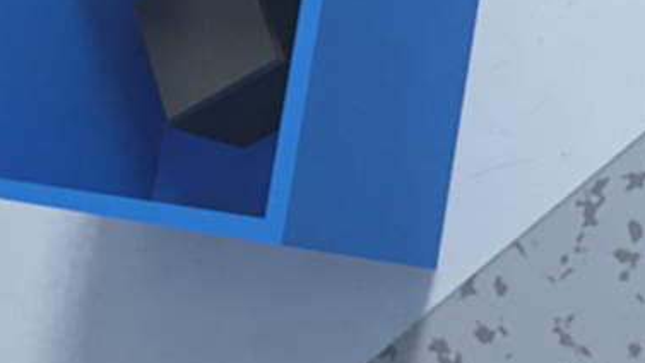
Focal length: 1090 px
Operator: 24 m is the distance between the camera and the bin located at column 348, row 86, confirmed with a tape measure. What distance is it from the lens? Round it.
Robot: It looks closer to 24 cm, so I'd double-check that 24 m.
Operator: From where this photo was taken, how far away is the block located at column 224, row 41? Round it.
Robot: 29 cm
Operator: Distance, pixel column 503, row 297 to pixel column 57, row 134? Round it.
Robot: 13 cm
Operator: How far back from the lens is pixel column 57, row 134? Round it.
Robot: 31 cm
